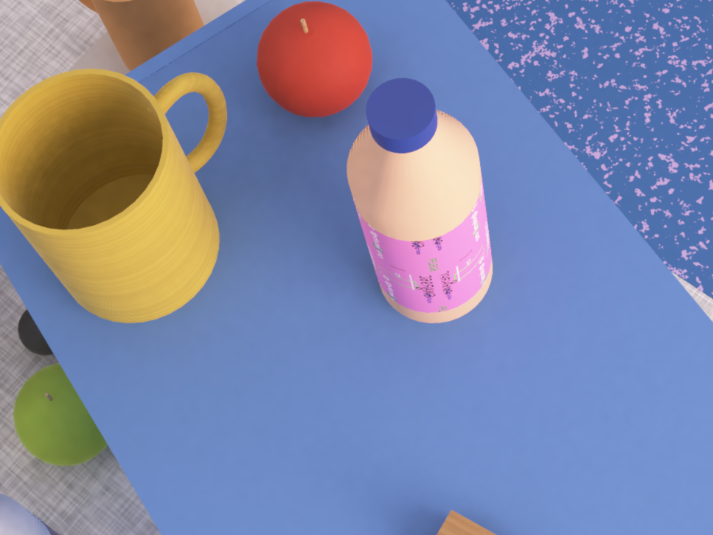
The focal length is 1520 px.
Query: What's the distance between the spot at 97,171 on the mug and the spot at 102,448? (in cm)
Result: 30.5 centimetres
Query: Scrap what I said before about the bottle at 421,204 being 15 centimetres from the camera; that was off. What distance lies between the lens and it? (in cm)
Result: 68.2 centimetres
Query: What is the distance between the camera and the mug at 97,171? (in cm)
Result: 84.1 centimetres
